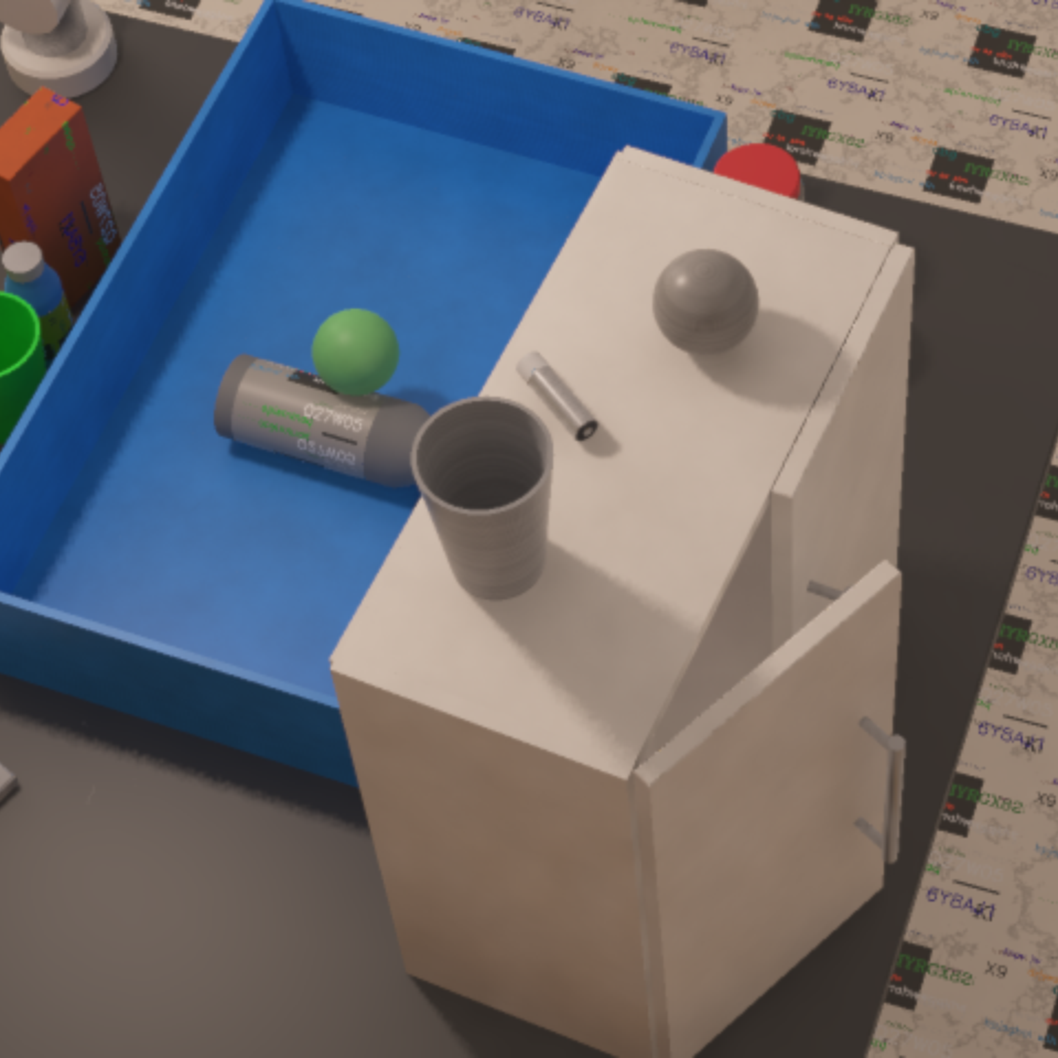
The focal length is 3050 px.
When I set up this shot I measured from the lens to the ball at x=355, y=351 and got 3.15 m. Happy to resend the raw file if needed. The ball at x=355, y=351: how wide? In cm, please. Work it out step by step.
Distance ≈ 315.0 cm, as given
Opposite edges: (314, 352), (397, 352)
Size in the image = 397 - 314 = 83 px
Real size = distance * size in the image / focal length = 315.0 * 83 / 3050 = 8.6 cm
